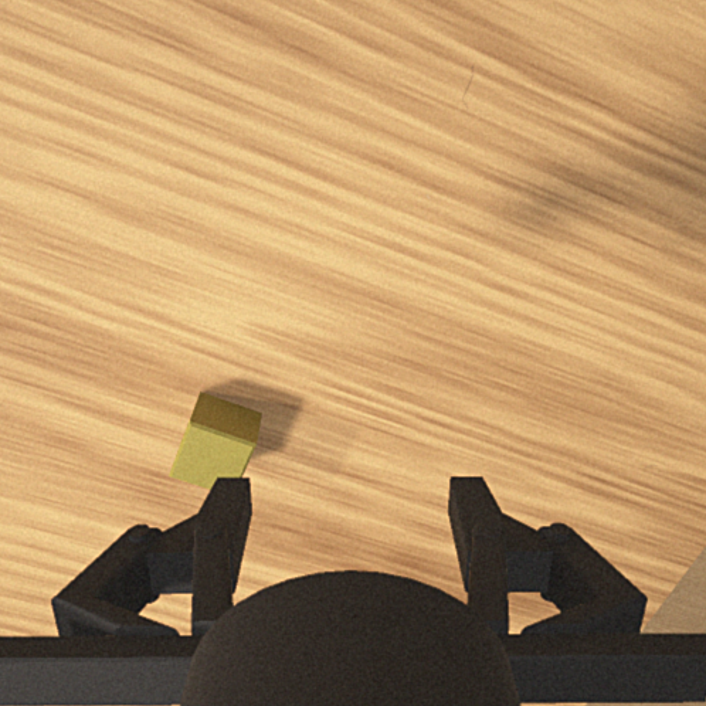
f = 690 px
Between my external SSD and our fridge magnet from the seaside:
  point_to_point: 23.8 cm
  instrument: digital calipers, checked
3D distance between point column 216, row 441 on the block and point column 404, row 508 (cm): 10.5
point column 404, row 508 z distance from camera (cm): 33.7
